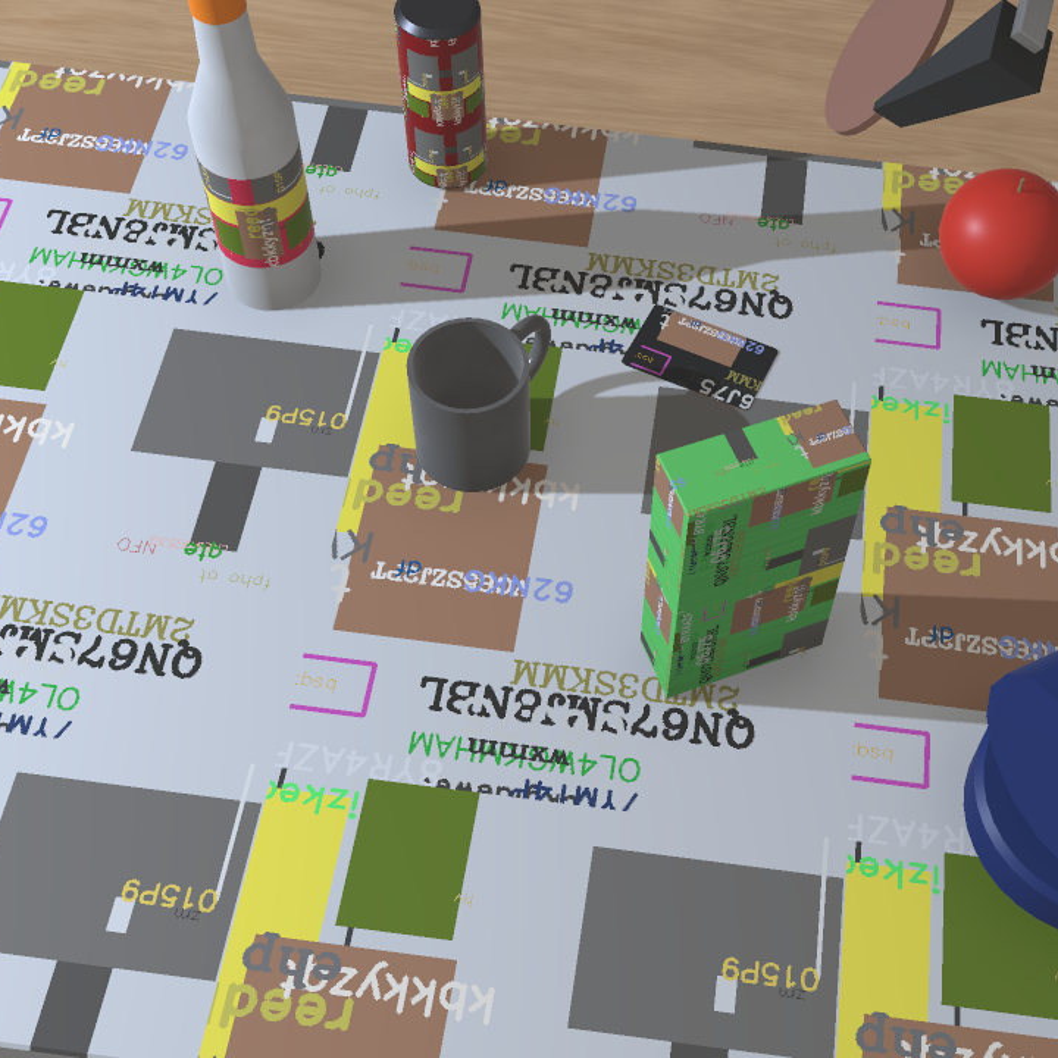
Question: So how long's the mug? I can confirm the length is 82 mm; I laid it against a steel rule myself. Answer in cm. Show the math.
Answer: Actual size = 8.2 cm, as given
So the length is 8.2 cm.
